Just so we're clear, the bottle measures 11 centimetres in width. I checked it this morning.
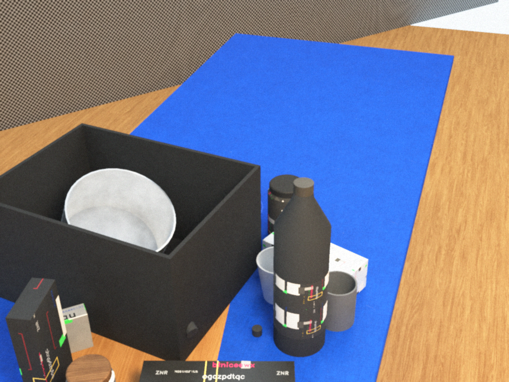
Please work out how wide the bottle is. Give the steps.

Real size ~ 11.0 cm (given)
No estimate is needed, so the answer is 11.0 cm.
